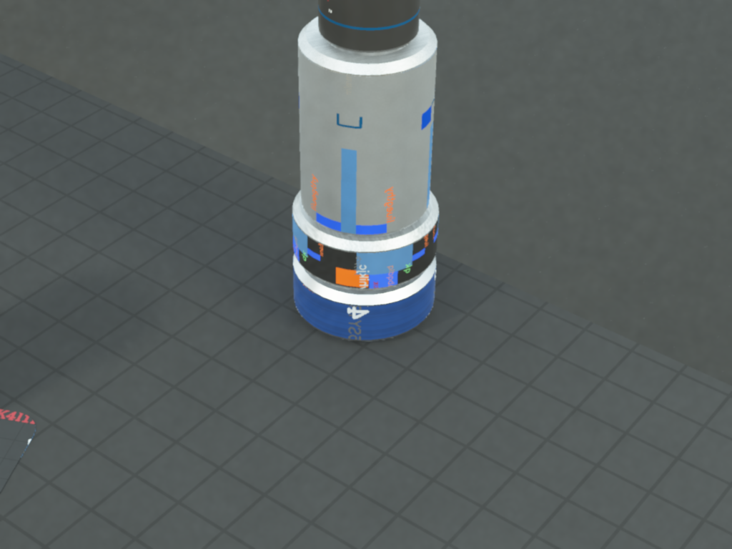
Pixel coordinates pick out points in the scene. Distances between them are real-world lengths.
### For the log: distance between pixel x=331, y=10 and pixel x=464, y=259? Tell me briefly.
The Euclidean distance from pixel x=331, y=10 to pixel x=464, y=259 measures 1550 mm.

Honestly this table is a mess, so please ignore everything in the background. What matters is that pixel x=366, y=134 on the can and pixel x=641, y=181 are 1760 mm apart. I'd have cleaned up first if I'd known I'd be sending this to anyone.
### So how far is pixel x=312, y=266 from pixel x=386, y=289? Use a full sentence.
The segment joining pixel x=312, y=266 and pixel x=386, y=289 has a length of 45 mm.

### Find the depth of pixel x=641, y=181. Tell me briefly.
The camera sees pixel x=641, y=181 at a depth of 2434 mm.

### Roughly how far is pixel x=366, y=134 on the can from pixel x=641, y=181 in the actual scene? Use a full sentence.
The straight-line distance between pixel x=366, y=134 on the can and pixel x=641, y=181 is 1760 mm.

